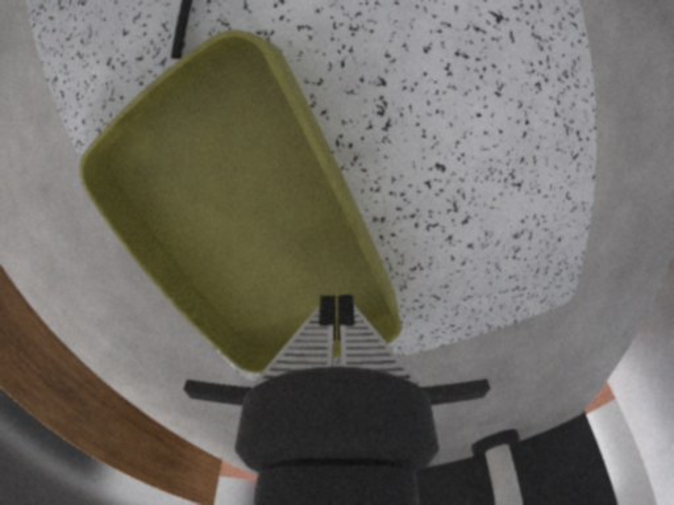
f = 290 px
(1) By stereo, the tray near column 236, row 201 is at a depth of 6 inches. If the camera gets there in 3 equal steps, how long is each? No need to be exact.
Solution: 2 inches
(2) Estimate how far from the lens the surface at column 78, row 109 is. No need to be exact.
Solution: 5 inches
